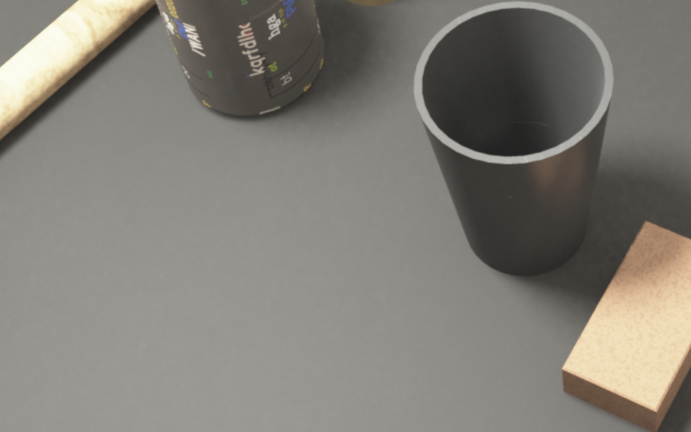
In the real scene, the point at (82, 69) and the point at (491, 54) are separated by 0.22 meters, point to point.
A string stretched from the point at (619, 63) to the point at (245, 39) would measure 0.17 meters.
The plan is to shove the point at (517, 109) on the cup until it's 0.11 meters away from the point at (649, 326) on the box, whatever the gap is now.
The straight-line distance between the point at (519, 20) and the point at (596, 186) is 0.1 meters.
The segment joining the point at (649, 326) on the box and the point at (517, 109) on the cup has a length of 0.1 meters.
